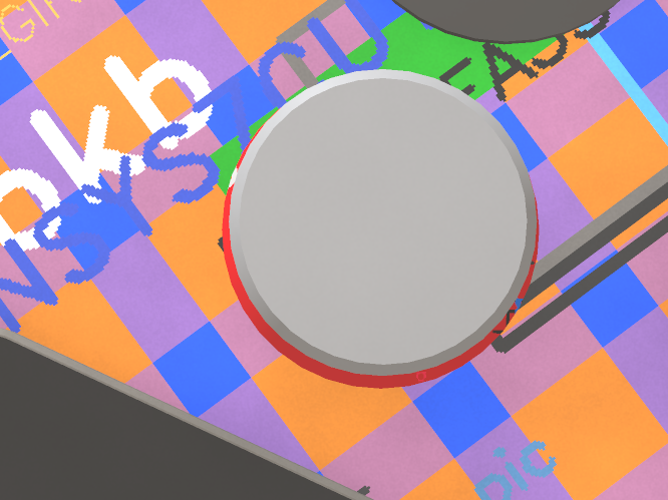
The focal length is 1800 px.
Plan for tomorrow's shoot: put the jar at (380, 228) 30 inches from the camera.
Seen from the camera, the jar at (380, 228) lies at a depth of 13 inches.
